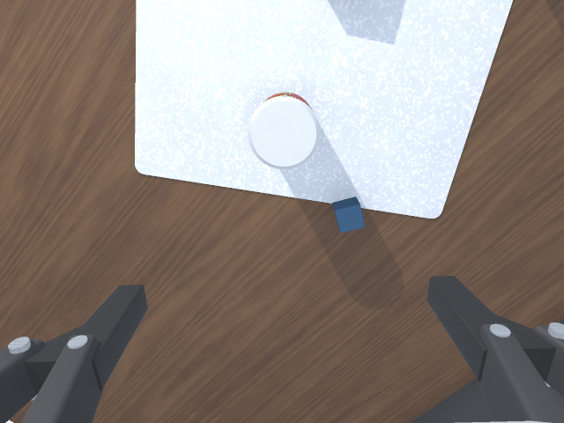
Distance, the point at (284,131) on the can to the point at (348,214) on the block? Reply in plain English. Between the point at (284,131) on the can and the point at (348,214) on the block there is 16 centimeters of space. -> Straight-line distance, the point at (284,131) on the can to the point at (348,214) on the block: 16 centimeters.
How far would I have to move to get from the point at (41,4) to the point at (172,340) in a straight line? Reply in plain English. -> The distance from the point at (41,4) to the point at (172,340) is 49.2 centimeters.
